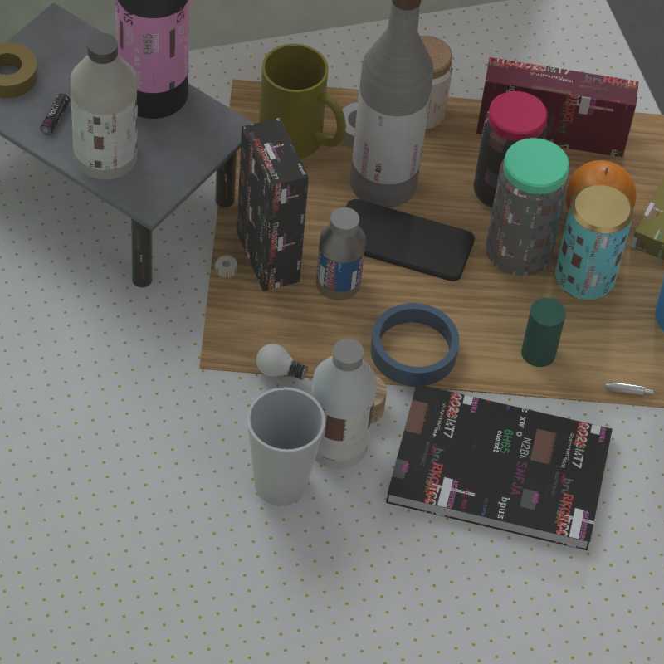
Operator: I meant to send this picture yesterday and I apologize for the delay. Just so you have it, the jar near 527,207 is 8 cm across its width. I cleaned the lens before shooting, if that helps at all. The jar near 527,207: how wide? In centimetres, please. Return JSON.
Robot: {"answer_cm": 8}
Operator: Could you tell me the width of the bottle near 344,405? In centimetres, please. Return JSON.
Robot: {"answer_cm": 6}
